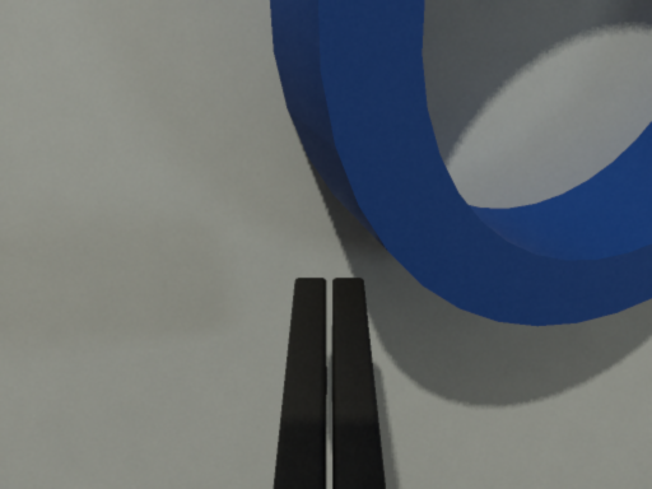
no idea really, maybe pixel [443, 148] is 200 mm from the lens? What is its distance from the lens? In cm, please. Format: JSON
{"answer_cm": 9.4}

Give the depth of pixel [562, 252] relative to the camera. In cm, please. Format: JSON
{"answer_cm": 8.5}

